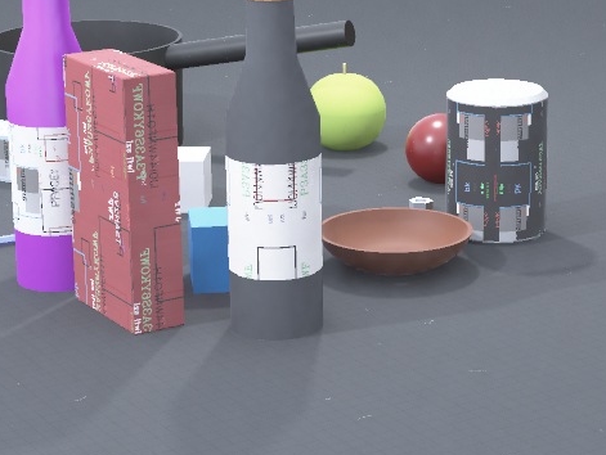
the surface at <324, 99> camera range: 166 centimetres
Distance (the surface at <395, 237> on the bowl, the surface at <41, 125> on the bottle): 28 centimetres
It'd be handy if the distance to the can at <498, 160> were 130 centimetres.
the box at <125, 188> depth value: 122 centimetres
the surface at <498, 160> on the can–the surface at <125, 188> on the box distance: 31 centimetres
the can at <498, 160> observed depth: 139 centimetres
